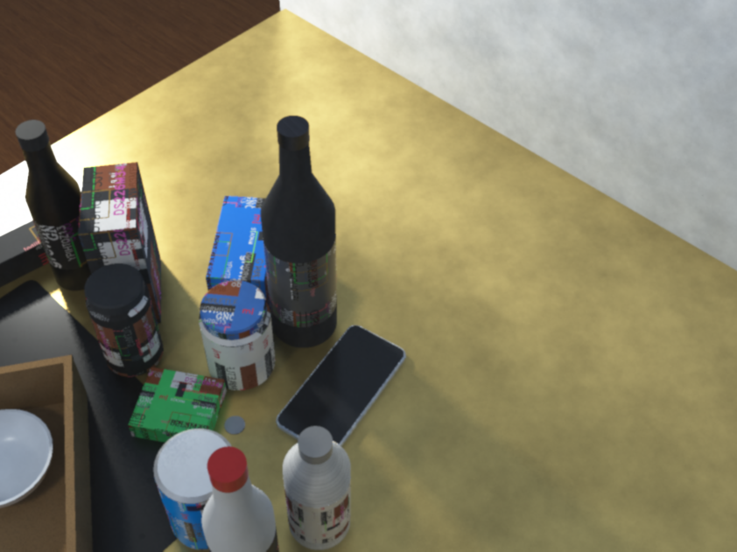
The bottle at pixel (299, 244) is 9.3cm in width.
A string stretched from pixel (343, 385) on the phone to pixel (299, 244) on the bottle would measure 23.6cm.
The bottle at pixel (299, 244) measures 9.3cm across.
